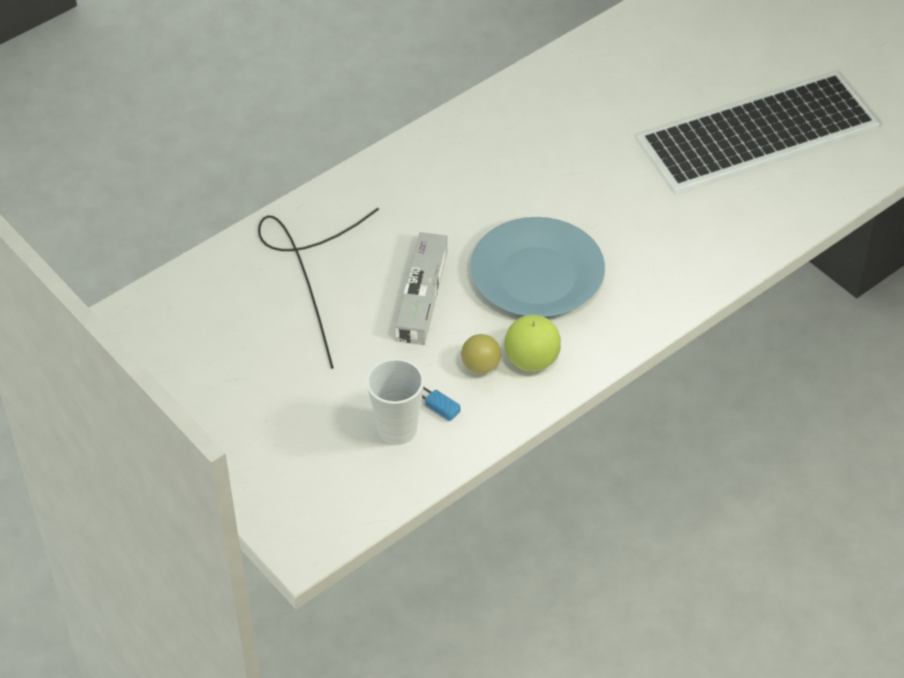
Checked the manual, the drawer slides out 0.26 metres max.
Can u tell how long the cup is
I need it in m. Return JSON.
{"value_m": 0.12}

